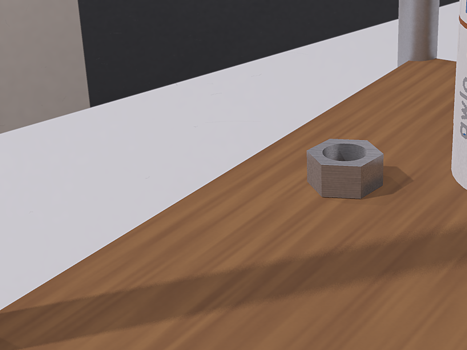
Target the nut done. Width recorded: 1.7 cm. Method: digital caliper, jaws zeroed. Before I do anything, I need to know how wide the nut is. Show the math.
Physical size = 1.7 cm (from the question)
No estimate is needed, so the answer is 1.7 cm.
